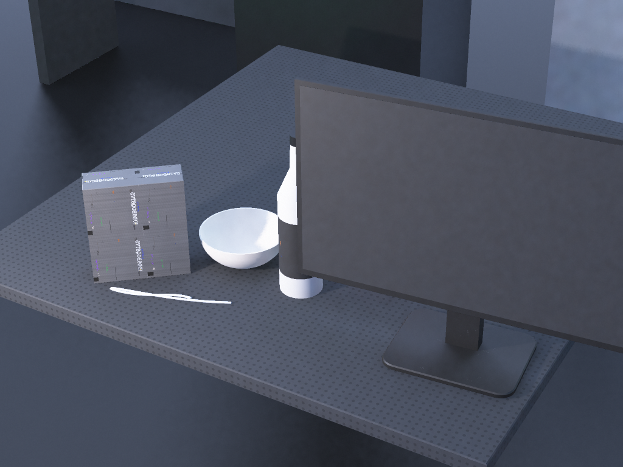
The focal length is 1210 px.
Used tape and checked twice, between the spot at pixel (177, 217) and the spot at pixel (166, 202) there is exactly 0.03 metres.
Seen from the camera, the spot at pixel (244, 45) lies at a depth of 2.99 metres.
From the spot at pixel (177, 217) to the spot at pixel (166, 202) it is 0.03 metres.
